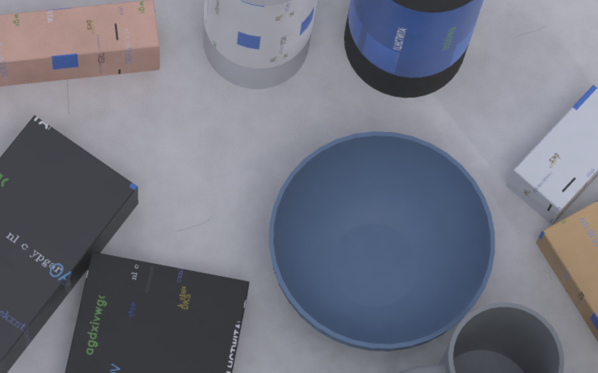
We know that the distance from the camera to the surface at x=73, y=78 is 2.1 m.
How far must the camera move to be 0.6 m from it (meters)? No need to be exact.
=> 1.5 m
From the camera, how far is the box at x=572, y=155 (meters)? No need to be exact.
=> roughly 2.1 m
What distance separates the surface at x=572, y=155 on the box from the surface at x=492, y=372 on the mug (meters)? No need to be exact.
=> roughly 0.2 m
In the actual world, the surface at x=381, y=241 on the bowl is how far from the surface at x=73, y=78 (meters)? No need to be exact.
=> roughly 0.3 m
